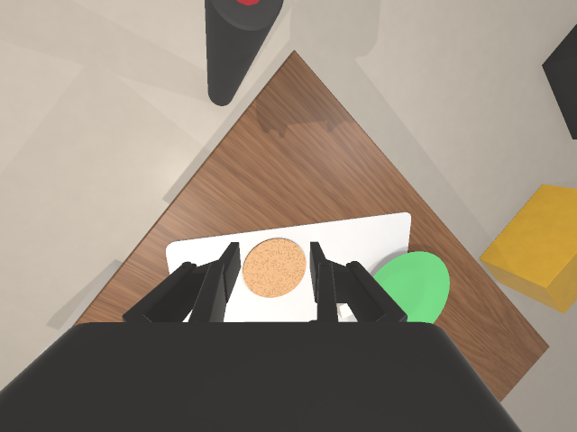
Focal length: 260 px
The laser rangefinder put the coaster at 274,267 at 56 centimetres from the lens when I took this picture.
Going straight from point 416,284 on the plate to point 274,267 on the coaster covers 41.3 centimetres.
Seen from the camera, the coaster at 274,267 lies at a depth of 56 centimetres.
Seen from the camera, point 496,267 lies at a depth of 206.2 centimetres.
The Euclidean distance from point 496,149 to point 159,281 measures 236 centimetres.
